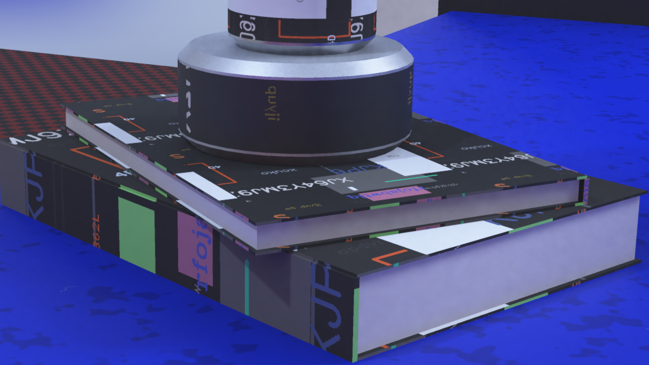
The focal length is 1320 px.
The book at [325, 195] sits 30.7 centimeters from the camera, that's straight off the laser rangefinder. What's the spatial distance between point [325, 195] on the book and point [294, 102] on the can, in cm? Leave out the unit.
3.1
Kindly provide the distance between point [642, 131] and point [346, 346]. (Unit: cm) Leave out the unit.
25.1
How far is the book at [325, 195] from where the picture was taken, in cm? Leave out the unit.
30.7
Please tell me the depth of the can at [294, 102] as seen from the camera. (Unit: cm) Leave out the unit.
32.6
